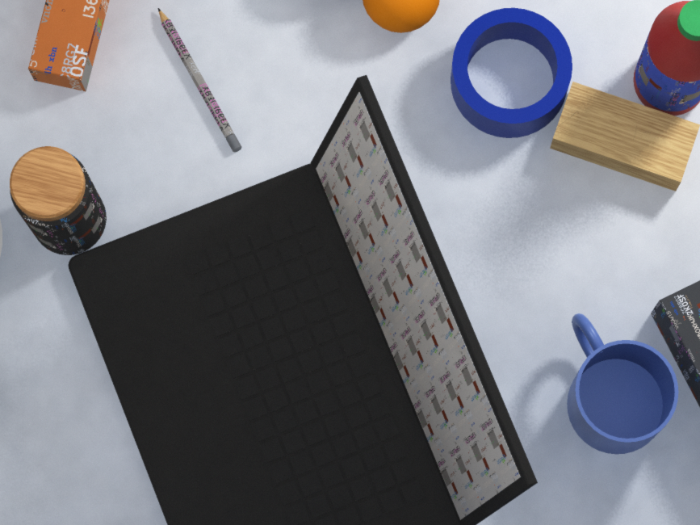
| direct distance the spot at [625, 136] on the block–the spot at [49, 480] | 0.56 m |
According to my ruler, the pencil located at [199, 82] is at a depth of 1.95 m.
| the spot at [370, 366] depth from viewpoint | 1.89 m |
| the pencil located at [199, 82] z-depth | 1.95 m |
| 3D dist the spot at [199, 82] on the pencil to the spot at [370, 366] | 0.29 m |
